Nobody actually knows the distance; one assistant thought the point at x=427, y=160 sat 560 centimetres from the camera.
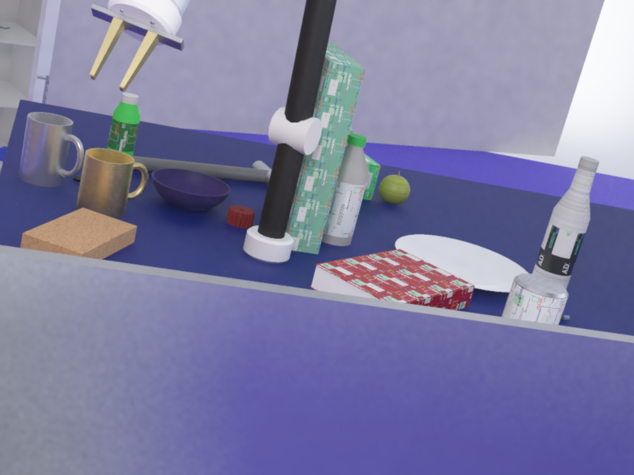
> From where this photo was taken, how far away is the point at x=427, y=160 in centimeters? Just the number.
587.6
